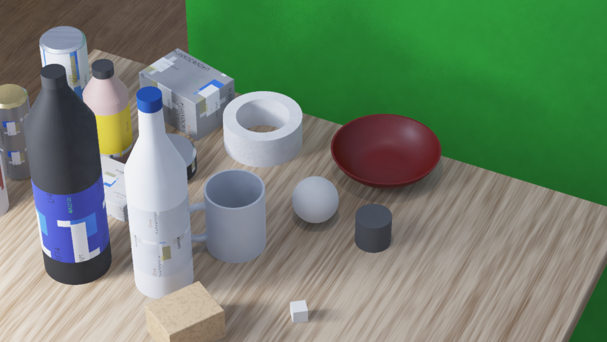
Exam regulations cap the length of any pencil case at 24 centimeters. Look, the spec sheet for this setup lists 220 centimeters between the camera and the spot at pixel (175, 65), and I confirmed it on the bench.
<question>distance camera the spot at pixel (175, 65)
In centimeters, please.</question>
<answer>220 centimeters</answer>
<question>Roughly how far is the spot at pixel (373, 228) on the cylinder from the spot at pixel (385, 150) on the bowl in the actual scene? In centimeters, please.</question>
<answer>Around 21 centimeters</answer>
